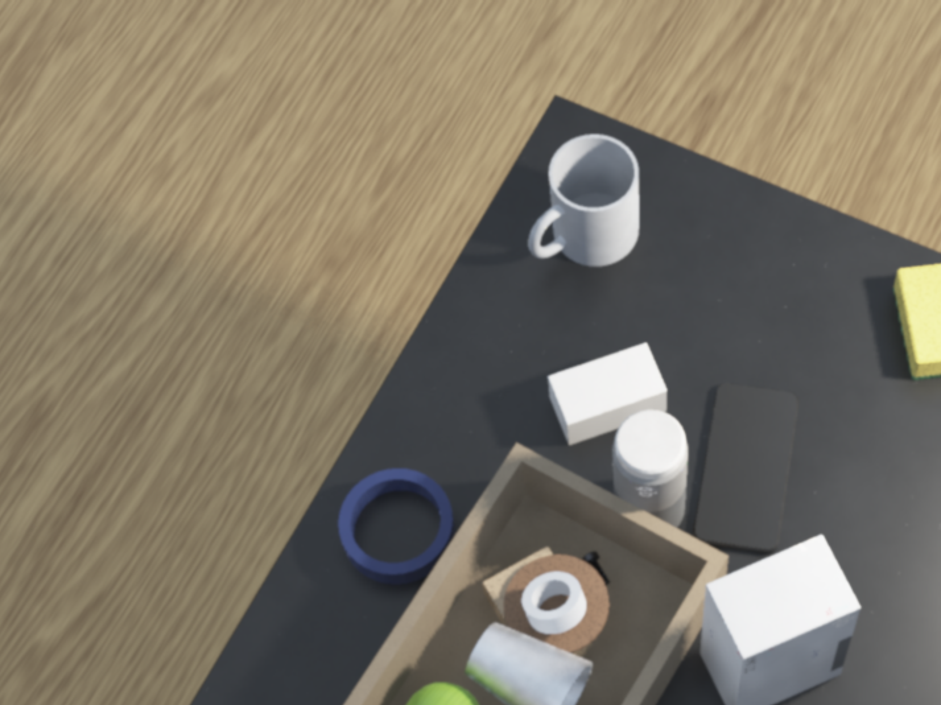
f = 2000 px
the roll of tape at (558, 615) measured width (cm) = 5
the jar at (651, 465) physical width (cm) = 6
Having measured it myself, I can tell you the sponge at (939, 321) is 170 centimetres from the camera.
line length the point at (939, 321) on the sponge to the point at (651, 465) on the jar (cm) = 32
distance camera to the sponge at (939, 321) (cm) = 170
